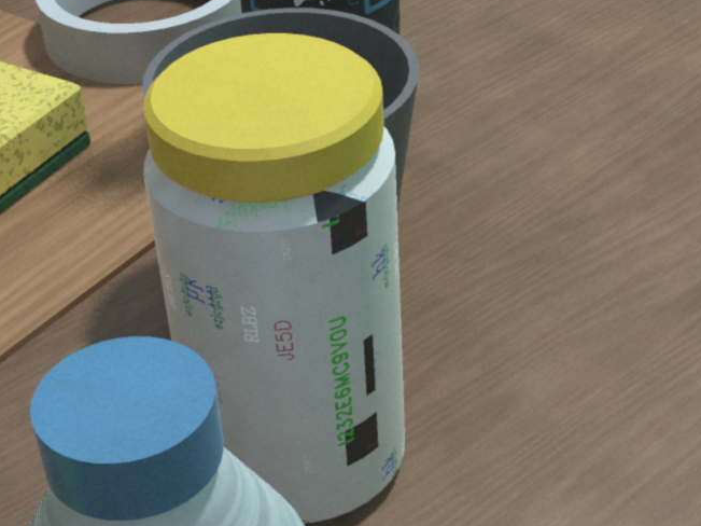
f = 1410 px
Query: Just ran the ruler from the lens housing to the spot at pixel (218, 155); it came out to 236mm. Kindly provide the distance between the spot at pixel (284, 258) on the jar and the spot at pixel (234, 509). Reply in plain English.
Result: Measured point to point, the spot at pixel (284, 258) on the jar and the spot at pixel (234, 509) are 76mm apart.
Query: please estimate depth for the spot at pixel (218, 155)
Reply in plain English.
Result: The spot at pixel (218, 155) has a depth from the camera of 236mm.
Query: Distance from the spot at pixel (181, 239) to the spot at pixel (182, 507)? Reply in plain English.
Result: The spot at pixel (182, 507) and the spot at pixel (181, 239) are 87mm apart.
